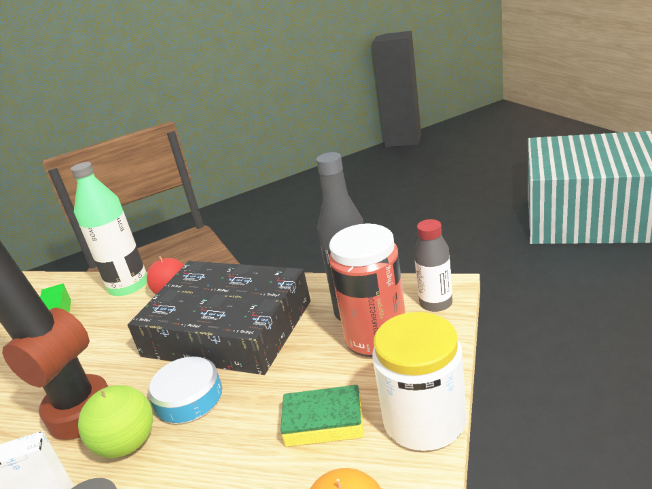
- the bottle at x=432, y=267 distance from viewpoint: 78.4 cm
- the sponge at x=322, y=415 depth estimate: 65.8 cm
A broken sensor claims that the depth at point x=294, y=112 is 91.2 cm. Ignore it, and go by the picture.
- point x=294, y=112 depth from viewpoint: 345 cm
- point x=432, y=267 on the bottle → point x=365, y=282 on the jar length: 12.7 cm
